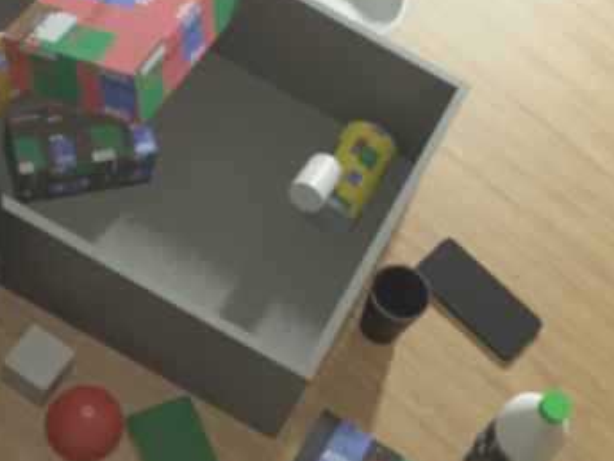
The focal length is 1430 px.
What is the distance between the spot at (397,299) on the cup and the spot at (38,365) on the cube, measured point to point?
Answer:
About 0.4 m.
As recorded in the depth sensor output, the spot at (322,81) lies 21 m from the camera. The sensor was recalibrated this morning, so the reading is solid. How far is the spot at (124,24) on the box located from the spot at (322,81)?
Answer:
About 0.28 m.
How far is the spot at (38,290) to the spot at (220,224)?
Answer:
About 0.23 m.
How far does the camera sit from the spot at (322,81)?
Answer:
It looks closer to 1.64 m, so I'd double-check that 21 m.
